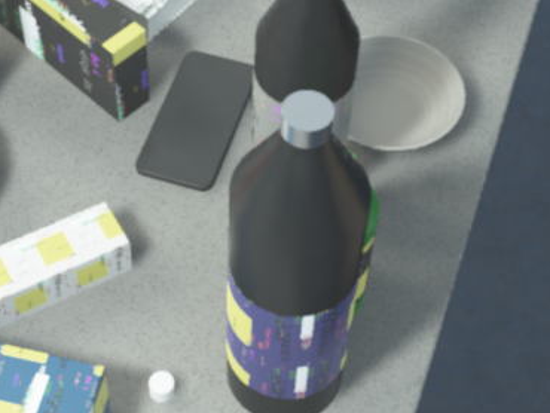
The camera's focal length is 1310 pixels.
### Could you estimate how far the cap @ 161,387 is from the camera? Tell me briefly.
Along the camera's viewing axis, the cap @ 161,387 is 96.7 cm out.

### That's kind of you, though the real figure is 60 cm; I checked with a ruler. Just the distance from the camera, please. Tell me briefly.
The cap @ 161,387 sits 60 cm from the camera.

